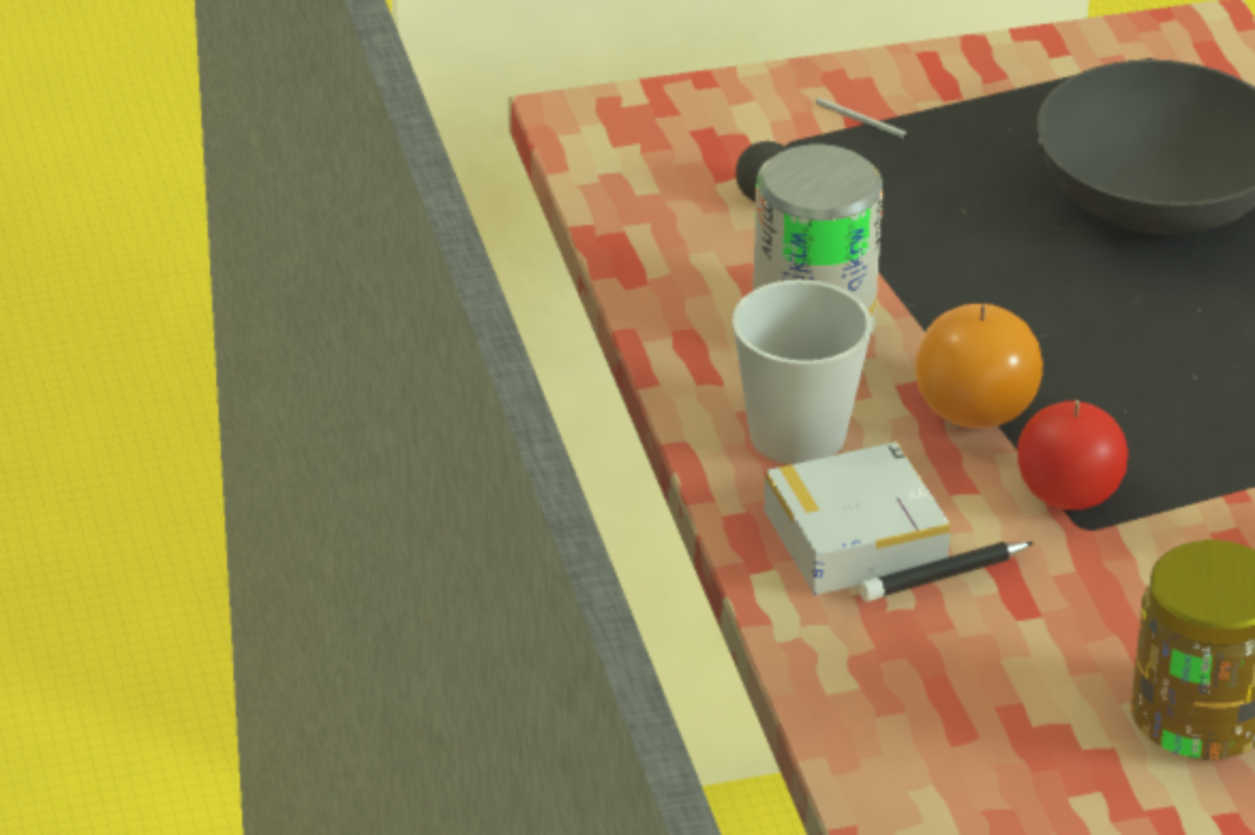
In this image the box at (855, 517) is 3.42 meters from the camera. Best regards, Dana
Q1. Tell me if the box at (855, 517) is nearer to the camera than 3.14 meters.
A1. No.

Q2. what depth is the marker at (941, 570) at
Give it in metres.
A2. Approximately 3.42 meters.

